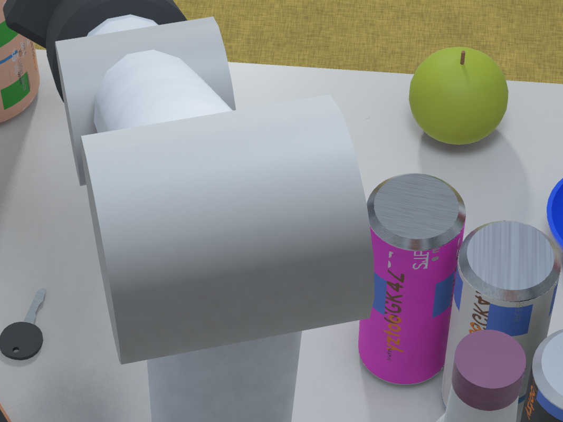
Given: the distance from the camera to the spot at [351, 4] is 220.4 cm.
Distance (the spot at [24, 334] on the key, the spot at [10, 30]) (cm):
19.6
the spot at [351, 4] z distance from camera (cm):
220.4
